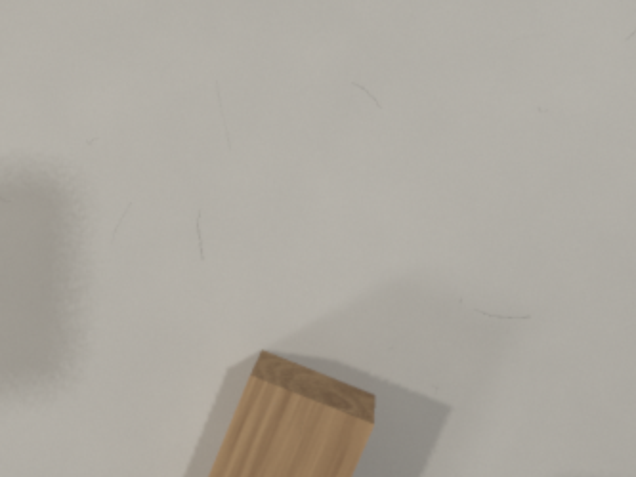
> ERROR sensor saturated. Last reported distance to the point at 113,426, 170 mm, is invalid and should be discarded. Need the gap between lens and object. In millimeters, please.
223
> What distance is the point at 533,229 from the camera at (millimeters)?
209
